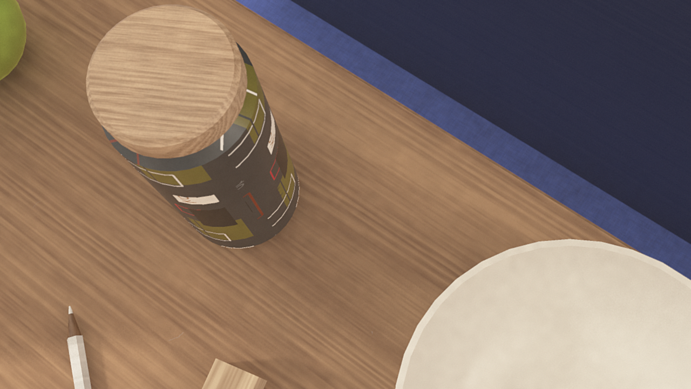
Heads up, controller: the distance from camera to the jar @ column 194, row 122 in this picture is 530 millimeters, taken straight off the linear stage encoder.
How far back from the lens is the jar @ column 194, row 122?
530 millimeters
